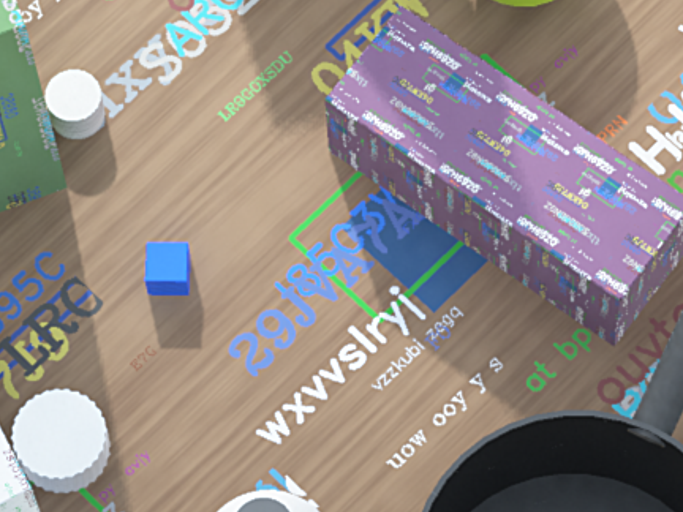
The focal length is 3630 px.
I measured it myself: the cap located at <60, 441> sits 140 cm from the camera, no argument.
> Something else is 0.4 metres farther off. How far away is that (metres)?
1.8 metres
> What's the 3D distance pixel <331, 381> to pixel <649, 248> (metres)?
approx. 0.14 metres
